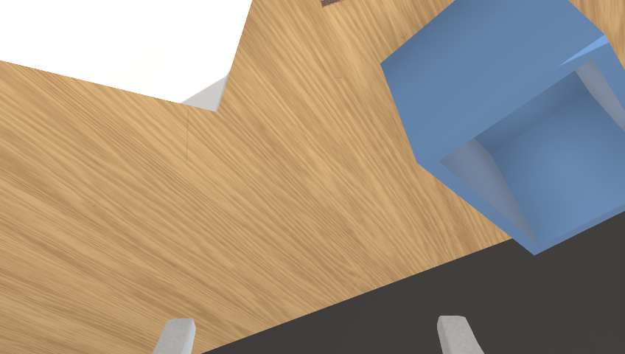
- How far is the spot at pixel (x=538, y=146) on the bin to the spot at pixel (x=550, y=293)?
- Approximately 12.3 inches.
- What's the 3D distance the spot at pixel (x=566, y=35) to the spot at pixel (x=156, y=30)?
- Approximately 6.1 inches.
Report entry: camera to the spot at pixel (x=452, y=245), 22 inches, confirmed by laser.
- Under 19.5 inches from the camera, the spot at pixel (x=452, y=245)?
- Nope.
